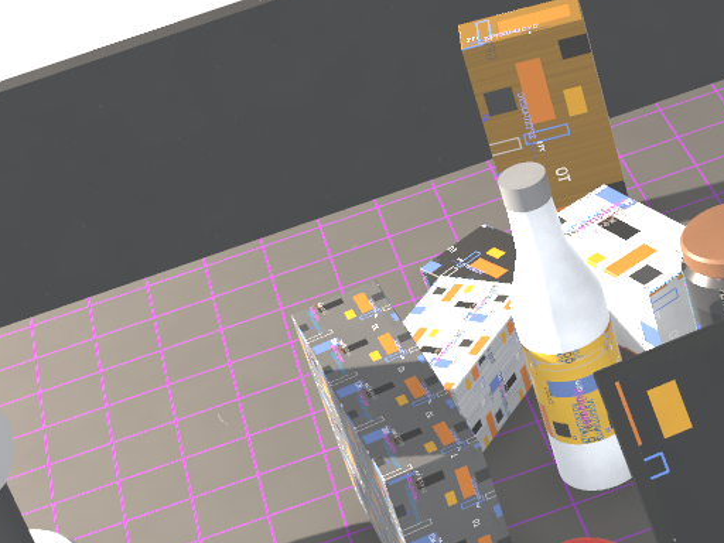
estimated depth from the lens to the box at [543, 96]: 1.69 meters.
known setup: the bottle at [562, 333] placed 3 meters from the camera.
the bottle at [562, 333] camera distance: 3 meters.
